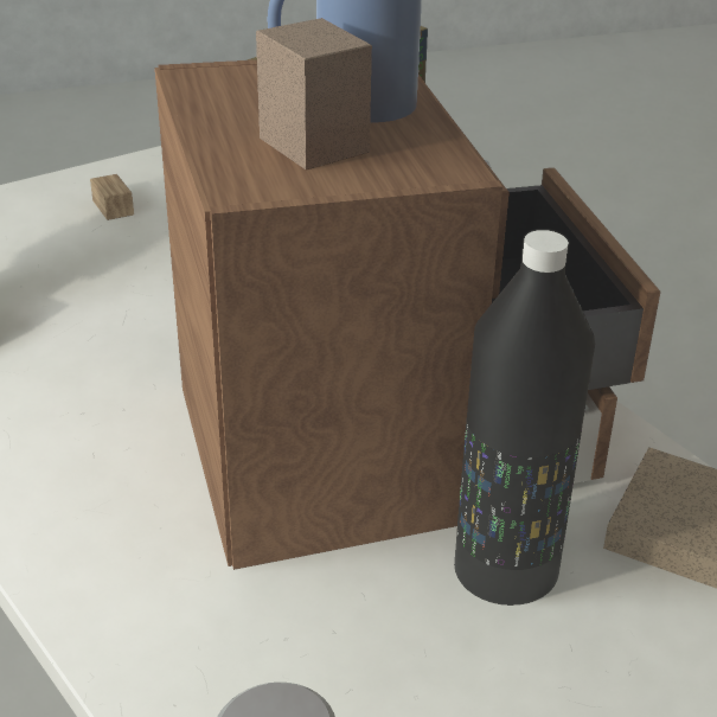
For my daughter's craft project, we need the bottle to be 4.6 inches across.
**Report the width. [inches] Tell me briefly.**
Looks like 3.3 inches.

